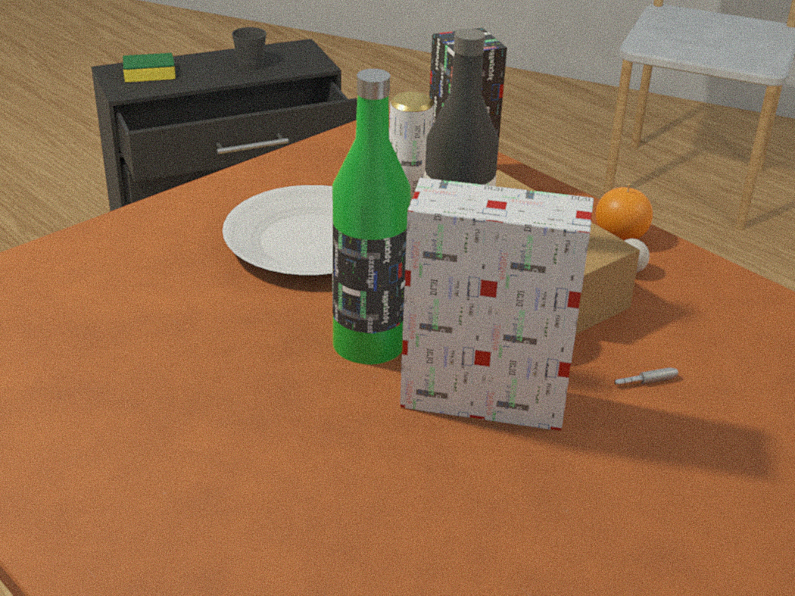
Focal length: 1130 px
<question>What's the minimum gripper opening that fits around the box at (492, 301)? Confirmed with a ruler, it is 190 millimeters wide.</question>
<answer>190 millimeters</answer>
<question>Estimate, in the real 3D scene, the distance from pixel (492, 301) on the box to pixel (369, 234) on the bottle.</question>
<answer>171 millimeters</answer>
